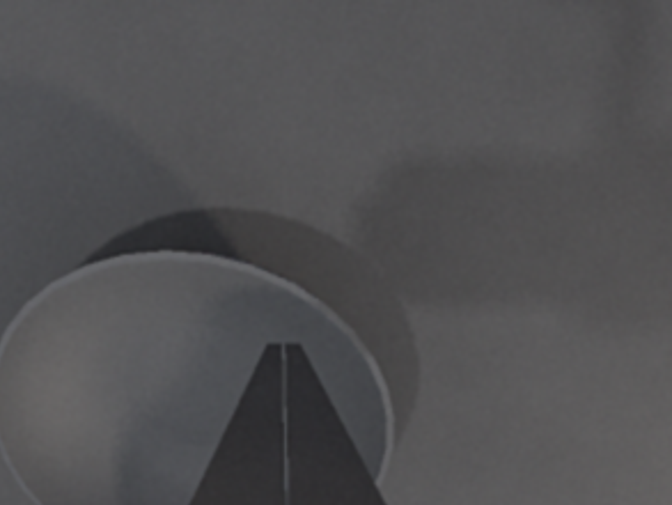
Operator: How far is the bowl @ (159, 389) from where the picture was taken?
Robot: 275 mm
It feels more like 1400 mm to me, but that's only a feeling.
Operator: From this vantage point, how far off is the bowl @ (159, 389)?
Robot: 275 mm
